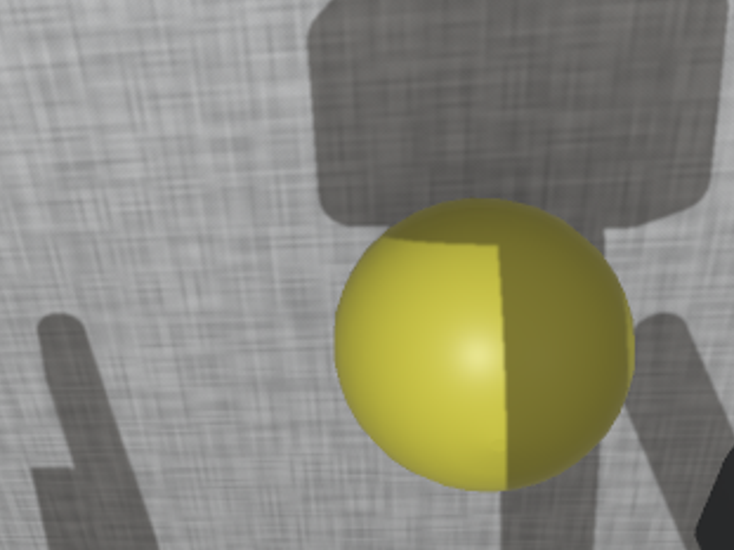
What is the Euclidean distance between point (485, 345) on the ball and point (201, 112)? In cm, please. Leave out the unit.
7.6
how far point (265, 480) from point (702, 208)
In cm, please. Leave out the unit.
12.6
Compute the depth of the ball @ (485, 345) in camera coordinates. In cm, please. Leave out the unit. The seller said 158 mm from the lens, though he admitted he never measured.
15.3
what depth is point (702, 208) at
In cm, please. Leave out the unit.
19.9
